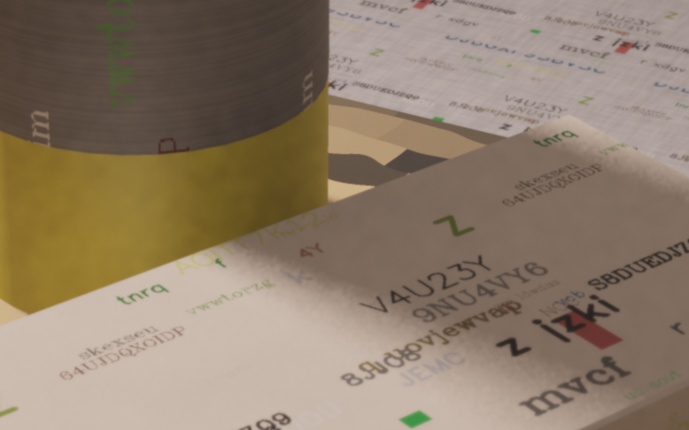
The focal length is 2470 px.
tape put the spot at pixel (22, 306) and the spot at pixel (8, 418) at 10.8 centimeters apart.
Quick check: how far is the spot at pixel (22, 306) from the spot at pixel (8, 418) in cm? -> 10.8 centimeters
